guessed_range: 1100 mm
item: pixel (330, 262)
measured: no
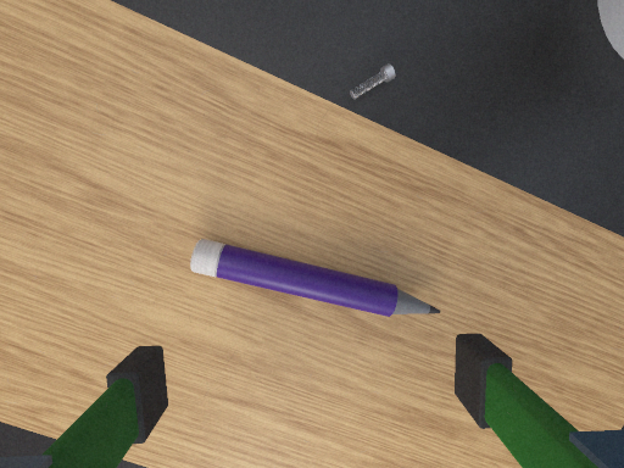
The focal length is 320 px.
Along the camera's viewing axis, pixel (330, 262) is 178 mm out.
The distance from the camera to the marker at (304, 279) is 160 mm.
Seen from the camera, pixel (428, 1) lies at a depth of 161 mm.
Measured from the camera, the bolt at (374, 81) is 160 mm away.
